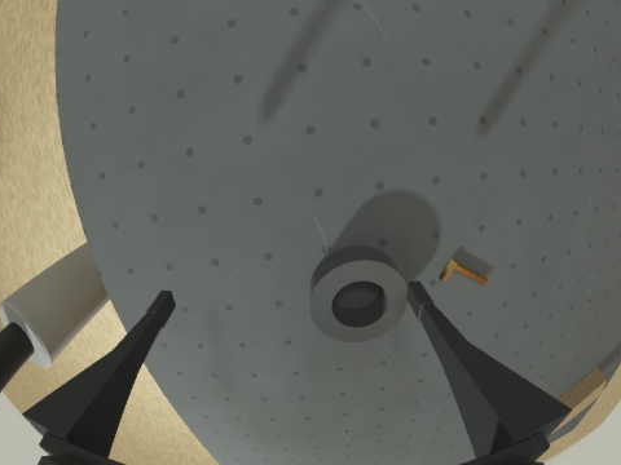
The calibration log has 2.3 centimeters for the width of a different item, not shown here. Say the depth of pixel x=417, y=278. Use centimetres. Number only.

16.9

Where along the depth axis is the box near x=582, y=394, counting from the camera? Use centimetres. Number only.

22

